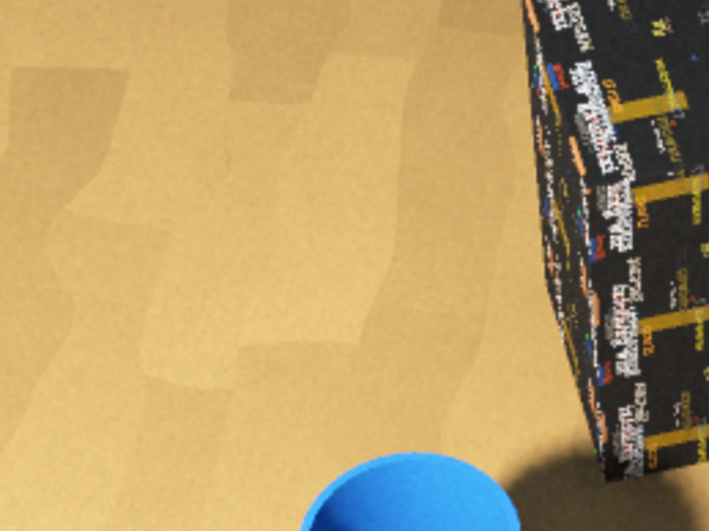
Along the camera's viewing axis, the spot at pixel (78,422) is 105.7 cm out.
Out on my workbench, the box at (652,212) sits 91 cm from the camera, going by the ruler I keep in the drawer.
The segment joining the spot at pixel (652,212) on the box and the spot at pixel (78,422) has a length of 25.8 cm.
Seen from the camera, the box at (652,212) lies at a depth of 91 cm.
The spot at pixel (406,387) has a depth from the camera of 105.4 cm.
